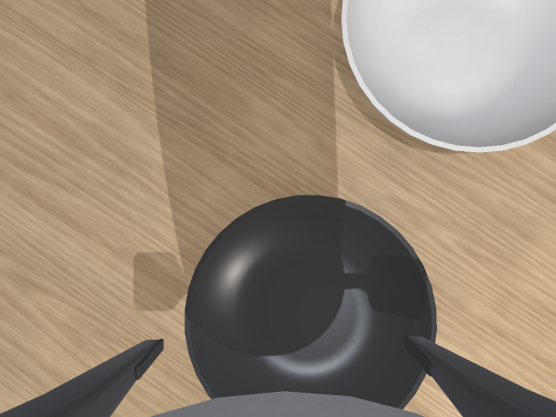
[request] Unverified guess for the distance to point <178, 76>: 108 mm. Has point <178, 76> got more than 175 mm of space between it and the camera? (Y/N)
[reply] Y
